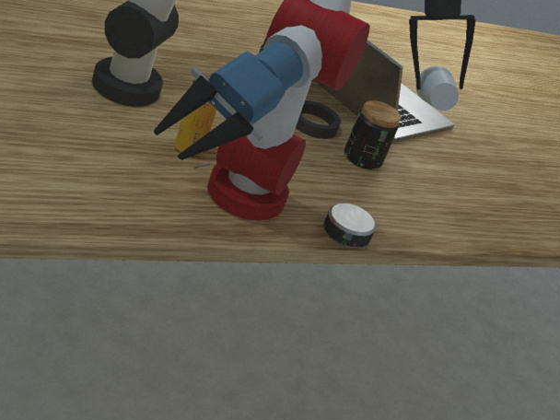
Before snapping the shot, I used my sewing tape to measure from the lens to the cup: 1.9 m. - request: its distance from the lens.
The answer is 1.9 m.
